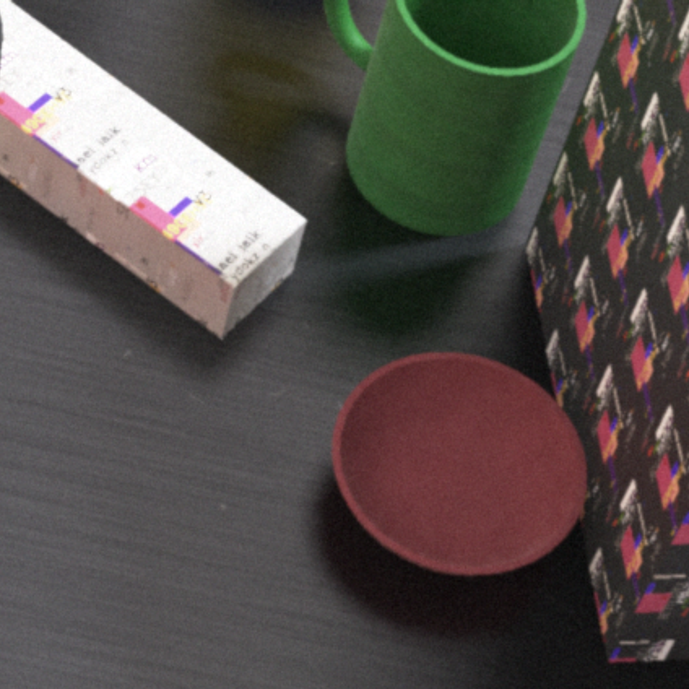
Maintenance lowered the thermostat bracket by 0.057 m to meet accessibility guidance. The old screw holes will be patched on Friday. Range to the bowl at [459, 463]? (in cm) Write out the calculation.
Real size ≈ 9.8 cm
Edge pixels: (333, 463), (585, 463)
Size in pixels = 585 - 333 = 252 px
Focal length ≈ 2860 px
Distance = focal length × real size / size in pixels = 2860 × 9.8 / 252 = 111.2 cm
